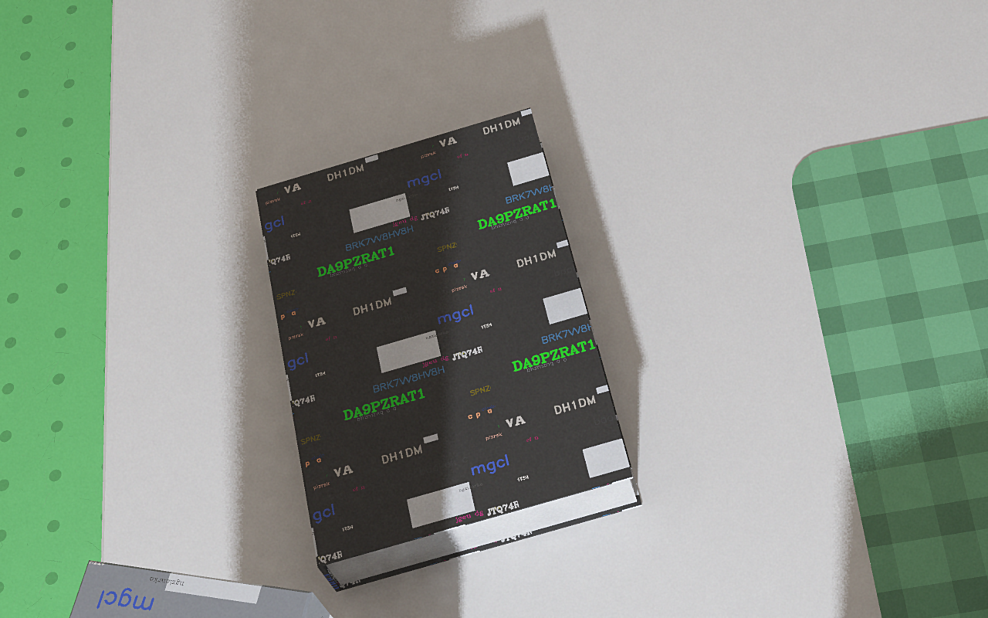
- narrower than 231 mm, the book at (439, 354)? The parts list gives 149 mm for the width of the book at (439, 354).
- yep
